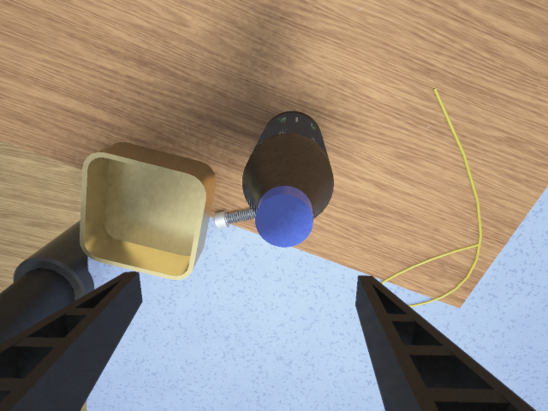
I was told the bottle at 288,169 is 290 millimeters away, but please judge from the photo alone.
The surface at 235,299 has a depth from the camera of 445 millimeters.
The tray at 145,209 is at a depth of 403 millimeters.
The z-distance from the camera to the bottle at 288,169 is 209 millimeters.
